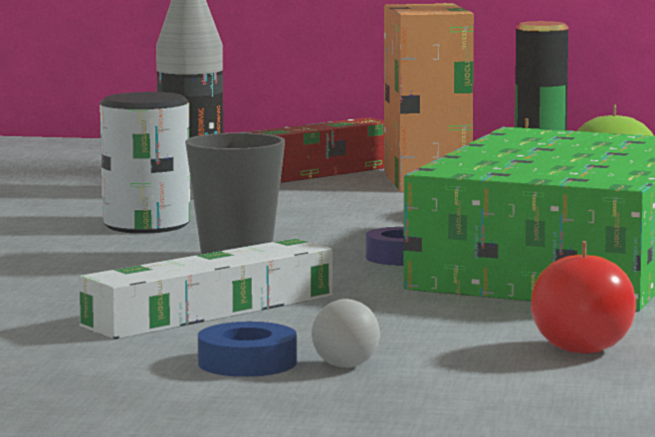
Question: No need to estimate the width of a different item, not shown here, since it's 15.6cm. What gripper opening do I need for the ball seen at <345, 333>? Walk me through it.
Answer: Depth: about 120.8 cm
Opposite edges: (312, 333), (378, 333)
Size in the image = 378 - 312 = 66 px
Focal length: about 1940 px
True size = depth * size in the image / focal length = 120.8 * 66 / 1940 = 4.1 cm
